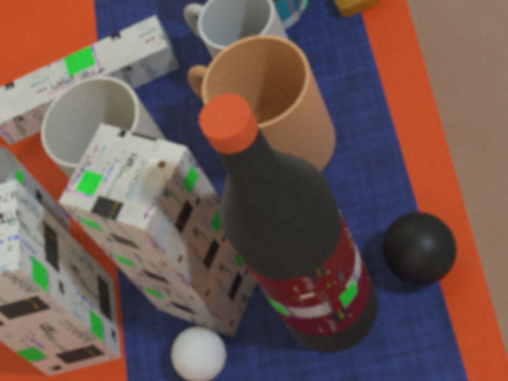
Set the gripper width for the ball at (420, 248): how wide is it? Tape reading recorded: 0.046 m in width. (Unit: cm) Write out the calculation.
True size = 4.6 cm (your figure)
There's nothing to calculate: the width is 4.6 cm.
